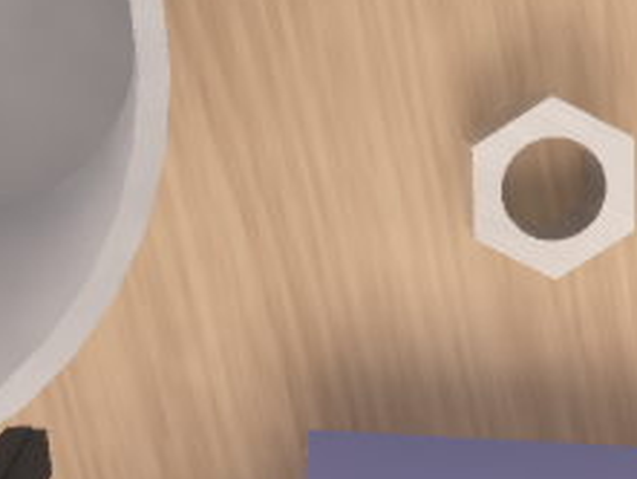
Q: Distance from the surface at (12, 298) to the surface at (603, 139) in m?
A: About 0.093m
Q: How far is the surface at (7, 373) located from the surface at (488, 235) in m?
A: About 0.09m
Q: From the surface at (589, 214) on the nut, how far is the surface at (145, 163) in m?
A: About 0.098m
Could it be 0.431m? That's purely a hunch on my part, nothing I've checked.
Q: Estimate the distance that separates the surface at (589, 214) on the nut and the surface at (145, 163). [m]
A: About 0.098m
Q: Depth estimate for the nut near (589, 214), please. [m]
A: About 0.187m
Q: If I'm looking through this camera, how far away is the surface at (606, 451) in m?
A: About 0.201m
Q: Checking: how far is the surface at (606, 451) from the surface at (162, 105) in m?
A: About 0.123m
